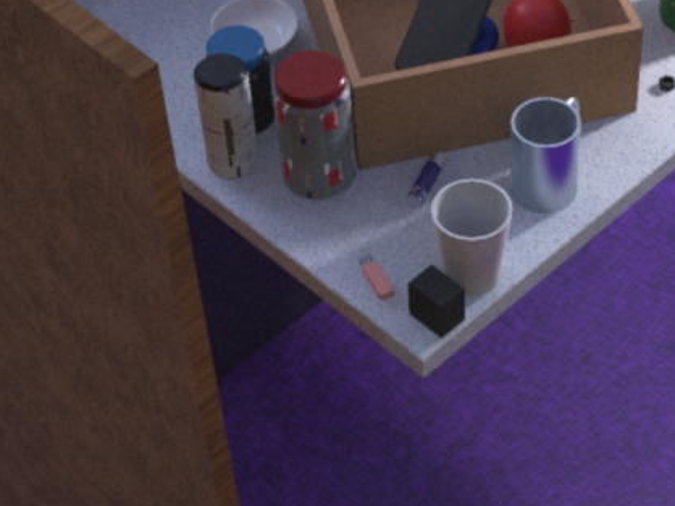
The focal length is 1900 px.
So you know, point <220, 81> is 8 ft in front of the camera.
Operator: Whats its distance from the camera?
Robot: Along the camera's viewing axis, point <220, 81> is 8 ft out.
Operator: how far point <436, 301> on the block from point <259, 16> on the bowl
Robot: A straight line from point <436, 301> on the block to point <259, 16> on the bowl would be 2.1 ft long.
